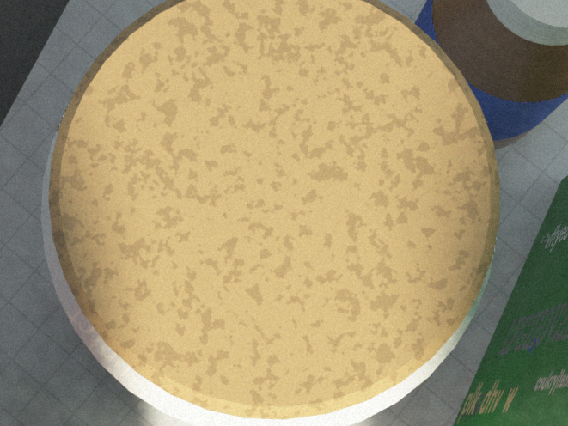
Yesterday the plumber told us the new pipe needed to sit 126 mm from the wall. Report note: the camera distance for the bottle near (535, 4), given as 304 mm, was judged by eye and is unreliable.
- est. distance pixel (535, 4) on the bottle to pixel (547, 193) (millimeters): 103
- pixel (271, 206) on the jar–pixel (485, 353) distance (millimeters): 153
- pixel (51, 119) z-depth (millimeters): 377
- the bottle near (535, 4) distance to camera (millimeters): 287
